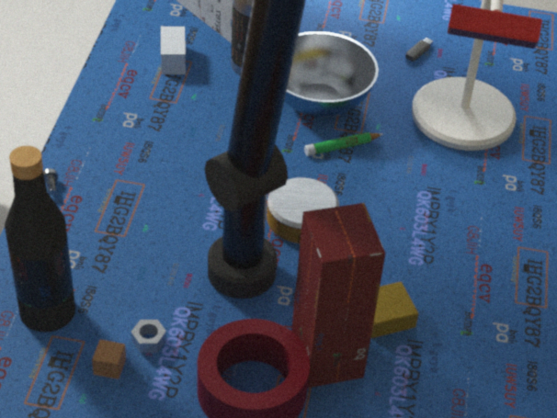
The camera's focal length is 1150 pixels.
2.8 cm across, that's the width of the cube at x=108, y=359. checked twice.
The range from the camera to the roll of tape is 110.1 cm.
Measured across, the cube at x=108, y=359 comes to 2.8 cm.
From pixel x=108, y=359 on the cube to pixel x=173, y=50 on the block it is 46.2 cm.
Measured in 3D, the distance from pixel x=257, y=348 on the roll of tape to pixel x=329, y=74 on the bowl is 44.4 cm.
